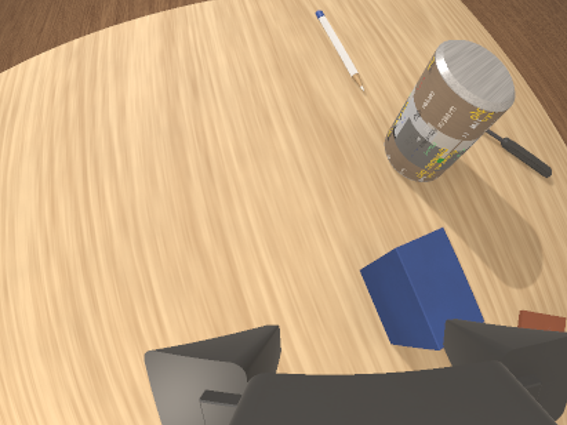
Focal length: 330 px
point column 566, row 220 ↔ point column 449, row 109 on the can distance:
24.5 cm
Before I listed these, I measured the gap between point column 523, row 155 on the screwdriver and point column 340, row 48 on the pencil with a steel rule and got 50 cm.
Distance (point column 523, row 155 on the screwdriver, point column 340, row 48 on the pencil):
50 cm
